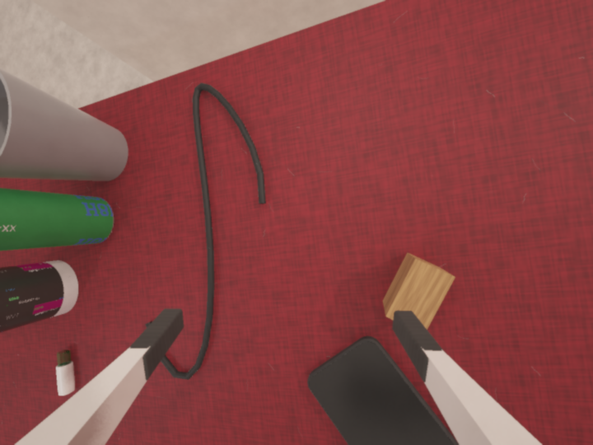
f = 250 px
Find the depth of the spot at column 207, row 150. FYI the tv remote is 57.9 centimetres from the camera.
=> ~25.7 centimetres.
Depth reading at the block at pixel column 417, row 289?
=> ~17.1 centimetres.
